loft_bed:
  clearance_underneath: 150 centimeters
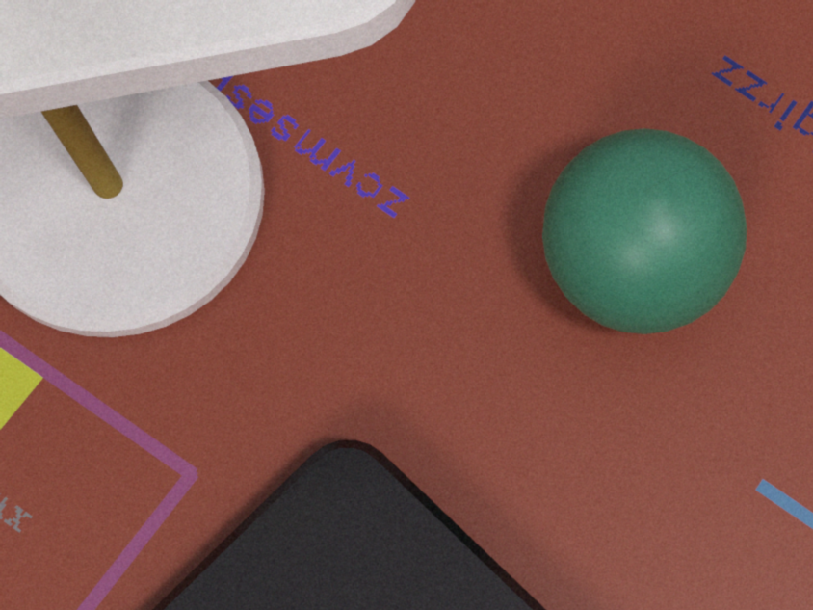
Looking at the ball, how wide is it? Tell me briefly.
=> In reality, the ball is 3.9 centimeters wide.
